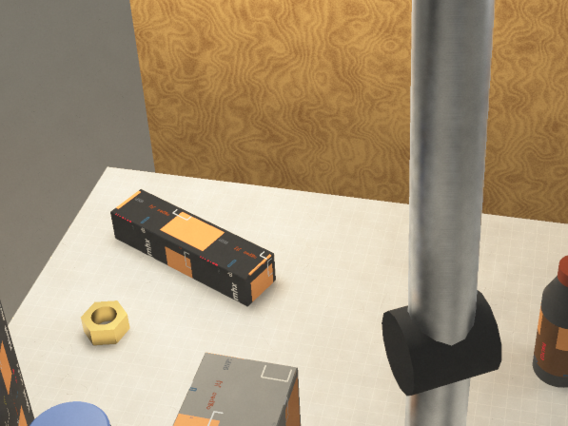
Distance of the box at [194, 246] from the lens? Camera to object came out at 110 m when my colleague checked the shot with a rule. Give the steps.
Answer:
110 m can't be right, so I'll go by the picture.
True size ≈ 5.8 cm
Endpoints: (180, 271), (205, 220)
Size in pixels = √((205 − 180)² + (271 − 220)²) = 57 px
Focal length ≈ 1050 px
Depth = focal length × true size ÷ size in pixels = 1050 × 5.8 ÷ 57 = 106.8 cm
